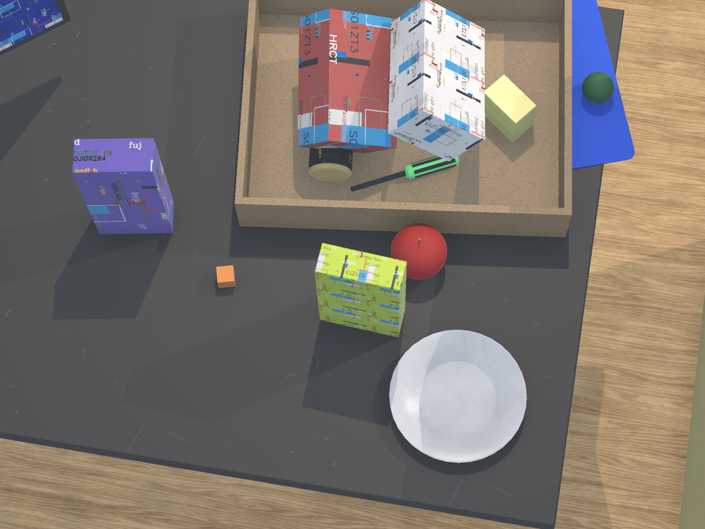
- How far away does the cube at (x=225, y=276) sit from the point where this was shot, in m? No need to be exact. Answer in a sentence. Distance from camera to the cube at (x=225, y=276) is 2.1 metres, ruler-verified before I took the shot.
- It's 2.1 metres away.
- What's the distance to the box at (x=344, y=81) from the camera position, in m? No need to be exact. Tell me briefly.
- 2.1 metres.
